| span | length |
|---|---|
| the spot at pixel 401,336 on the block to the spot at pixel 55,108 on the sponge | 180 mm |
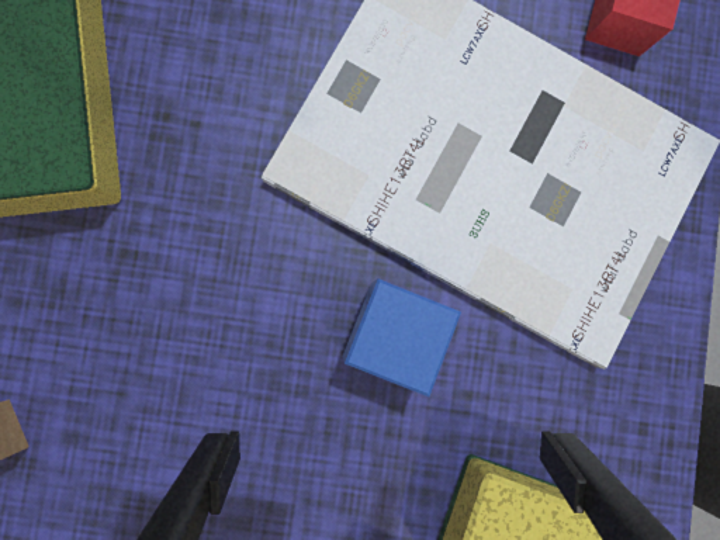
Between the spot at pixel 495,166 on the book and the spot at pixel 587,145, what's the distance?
49 mm

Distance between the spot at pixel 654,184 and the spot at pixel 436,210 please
114 mm

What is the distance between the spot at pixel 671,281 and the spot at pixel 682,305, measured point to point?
14 mm

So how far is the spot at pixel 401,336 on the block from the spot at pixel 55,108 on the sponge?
180 mm

